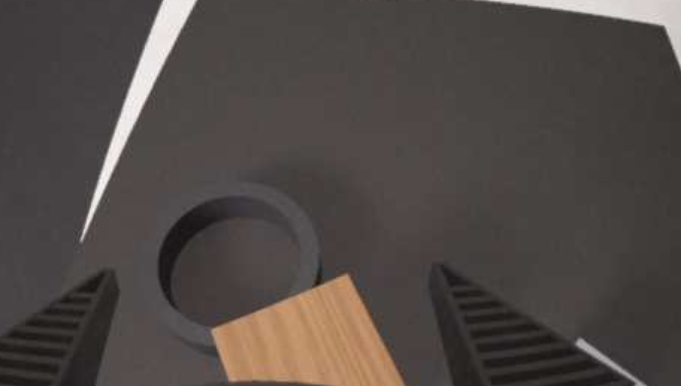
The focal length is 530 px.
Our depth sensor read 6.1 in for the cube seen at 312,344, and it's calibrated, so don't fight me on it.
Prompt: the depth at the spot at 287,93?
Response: 10.6 in.

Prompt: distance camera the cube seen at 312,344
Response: 6.1 in.

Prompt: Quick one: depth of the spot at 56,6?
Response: 42.5 in.

